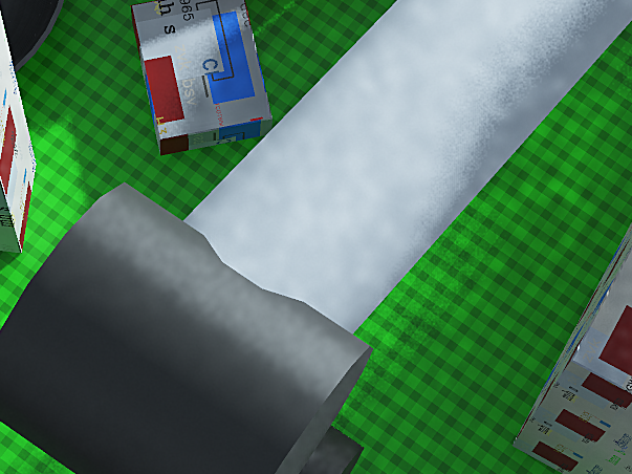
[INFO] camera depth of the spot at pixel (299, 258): 0.724 meters
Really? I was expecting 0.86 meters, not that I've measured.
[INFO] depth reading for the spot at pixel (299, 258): 0.724 meters
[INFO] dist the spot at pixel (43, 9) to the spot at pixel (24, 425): 0.586 meters
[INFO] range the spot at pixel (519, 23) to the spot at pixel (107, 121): 0.533 meters
